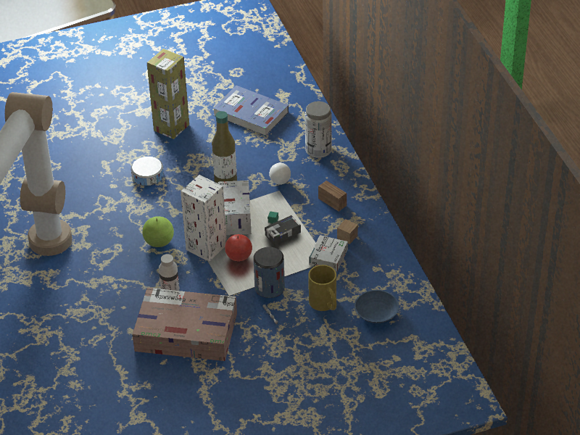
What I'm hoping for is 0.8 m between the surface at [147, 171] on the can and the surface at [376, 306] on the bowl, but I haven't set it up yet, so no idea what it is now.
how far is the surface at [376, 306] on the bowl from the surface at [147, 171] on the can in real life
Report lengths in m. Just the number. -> 0.7
